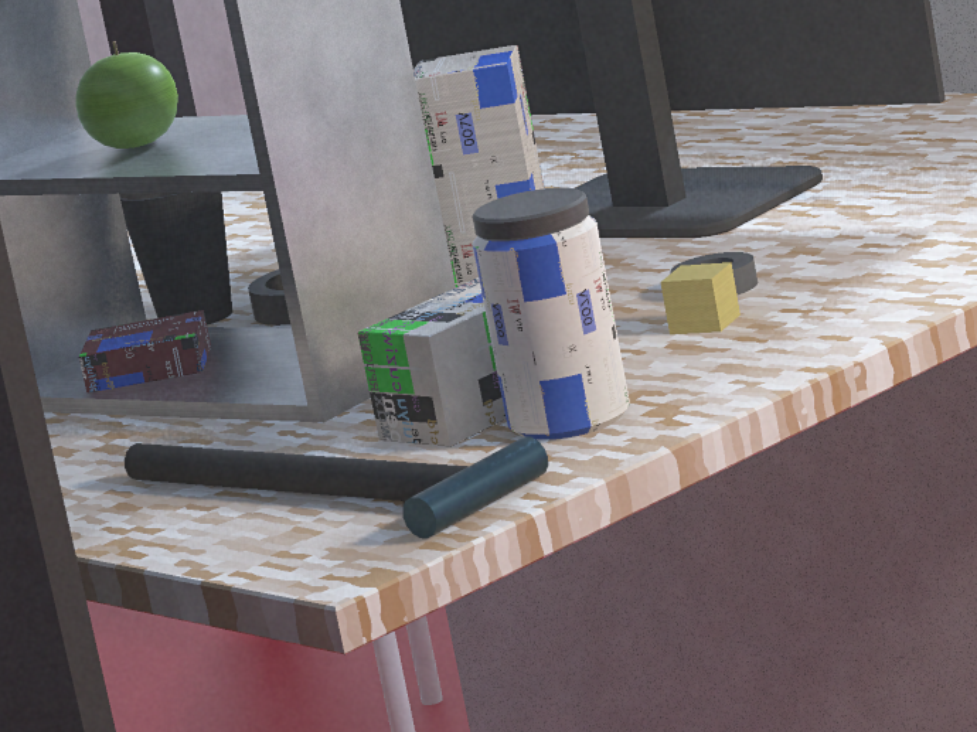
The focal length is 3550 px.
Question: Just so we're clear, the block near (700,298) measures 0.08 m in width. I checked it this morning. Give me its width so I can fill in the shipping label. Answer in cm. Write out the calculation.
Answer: True size ≈ 8.0 cm (given)
No estimate is needed, so the answer is 8.0 cm.
